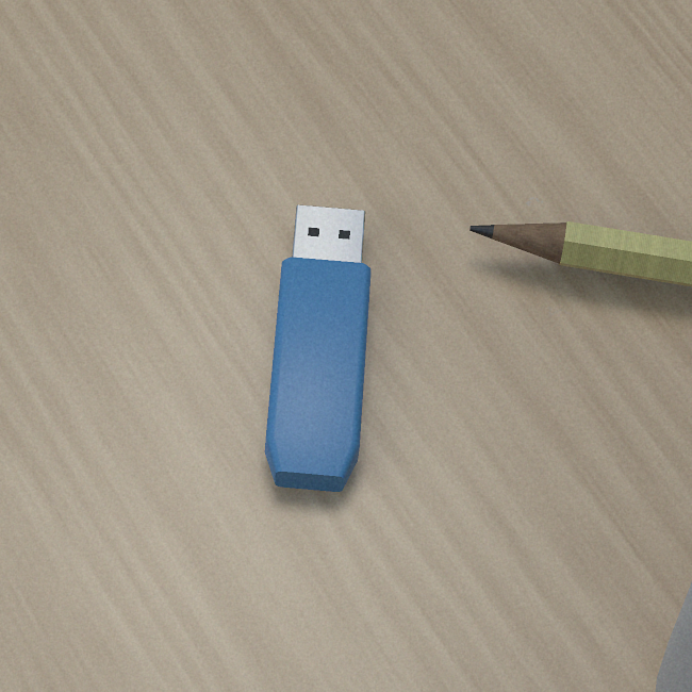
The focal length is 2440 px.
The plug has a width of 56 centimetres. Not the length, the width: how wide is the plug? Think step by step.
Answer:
56 centimetres can't be right, so I'll go by the picture.
Depth ≈ 40.4 cm
Opposite edges: (275, 344), (365, 352)
Size in the image = √((365 − 275)² + (352 − 344)²) = 90 px
Physical size = depth × size in the image / focal length = 40.4 × 90 / 2440 = 1.5 cm
